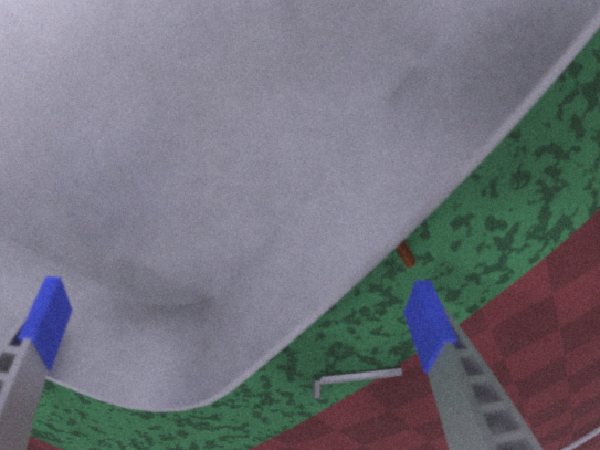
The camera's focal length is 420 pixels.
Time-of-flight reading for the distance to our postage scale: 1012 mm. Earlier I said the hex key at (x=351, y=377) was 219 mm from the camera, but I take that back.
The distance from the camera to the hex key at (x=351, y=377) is 172 mm.
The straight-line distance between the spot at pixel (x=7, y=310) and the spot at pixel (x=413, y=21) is 134 mm.
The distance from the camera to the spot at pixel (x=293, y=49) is 91 mm.
